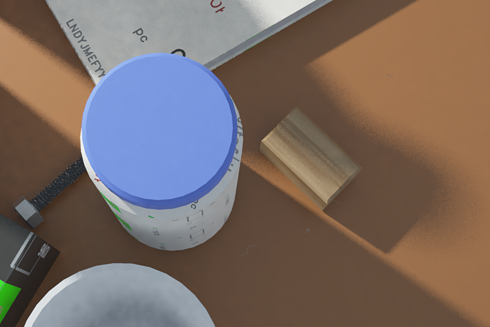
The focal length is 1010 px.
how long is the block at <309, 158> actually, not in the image 48 millimetres
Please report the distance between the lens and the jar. 400 millimetres
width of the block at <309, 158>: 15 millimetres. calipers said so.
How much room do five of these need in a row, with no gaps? 75 millimetres
